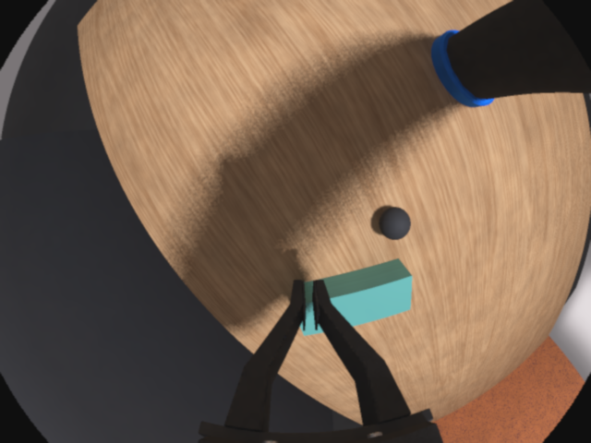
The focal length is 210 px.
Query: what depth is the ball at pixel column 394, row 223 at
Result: 0.16 meters
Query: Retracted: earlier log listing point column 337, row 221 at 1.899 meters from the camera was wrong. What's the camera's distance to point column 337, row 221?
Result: 0.191 meters
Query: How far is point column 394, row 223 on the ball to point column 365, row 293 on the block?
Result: 0.07 meters
